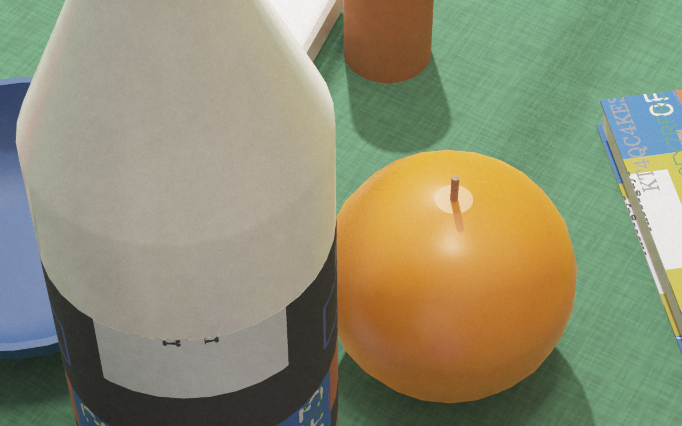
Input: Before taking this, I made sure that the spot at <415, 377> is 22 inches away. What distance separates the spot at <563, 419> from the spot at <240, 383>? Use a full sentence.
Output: The spot at <563, 419> and the spot at <240, 383> are 7 inches apart.
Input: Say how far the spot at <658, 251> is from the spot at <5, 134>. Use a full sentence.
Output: From the spot at <658, 251> to the spot at <5, 134> it is 10 inches.
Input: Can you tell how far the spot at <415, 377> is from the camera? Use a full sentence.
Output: The camera is separated from the spot at <415, 377> by 22 inches.
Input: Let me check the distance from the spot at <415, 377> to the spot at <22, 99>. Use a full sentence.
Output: Going straight from the spot at <415, 377> to the spot at <22, 99> covers 8 inches.
